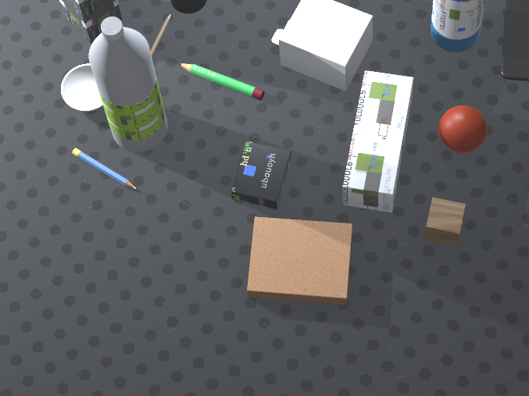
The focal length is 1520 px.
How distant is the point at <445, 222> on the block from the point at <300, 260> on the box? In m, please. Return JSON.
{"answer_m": 0.21}
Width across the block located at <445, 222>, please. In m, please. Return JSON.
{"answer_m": 0.05}
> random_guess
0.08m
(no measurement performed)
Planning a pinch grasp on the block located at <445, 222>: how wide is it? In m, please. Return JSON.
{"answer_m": 0.05}
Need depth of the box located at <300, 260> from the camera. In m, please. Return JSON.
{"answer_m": 2.2}
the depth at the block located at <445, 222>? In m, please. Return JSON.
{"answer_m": 2.18}
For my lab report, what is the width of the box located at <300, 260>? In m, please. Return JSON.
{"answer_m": 0.14}
